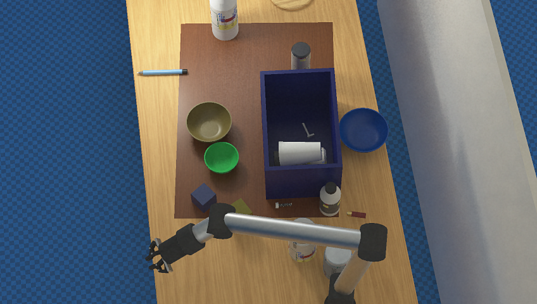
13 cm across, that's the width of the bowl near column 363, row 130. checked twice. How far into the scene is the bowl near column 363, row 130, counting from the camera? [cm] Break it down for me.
Real span ≈ 13.0 cm (given)
Edge pixels: (339, 130), (388, 130)
Span in the image = 388 - 339 = 49 px
Focal length ≈ 1270 px
Depth = focal length × real span / span in the image = 1270 × 13.0 / 49 = 336.9 cm
